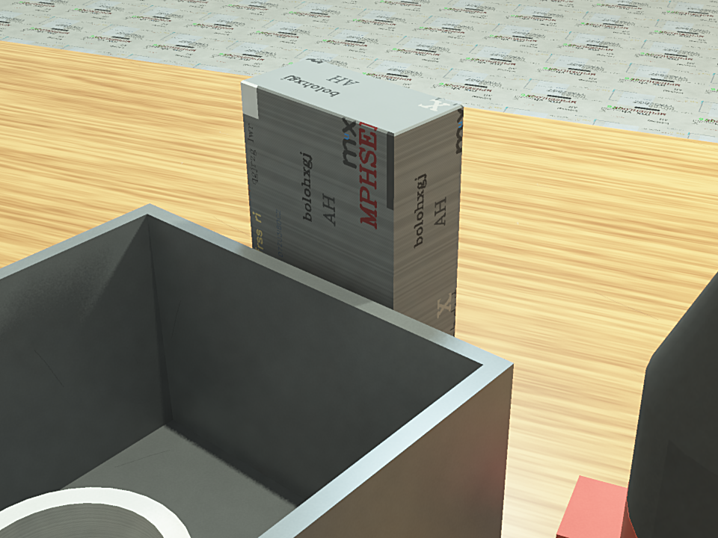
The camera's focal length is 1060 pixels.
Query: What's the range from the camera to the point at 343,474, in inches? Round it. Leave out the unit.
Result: 13
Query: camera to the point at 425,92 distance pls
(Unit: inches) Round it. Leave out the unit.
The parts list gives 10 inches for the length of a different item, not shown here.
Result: 130
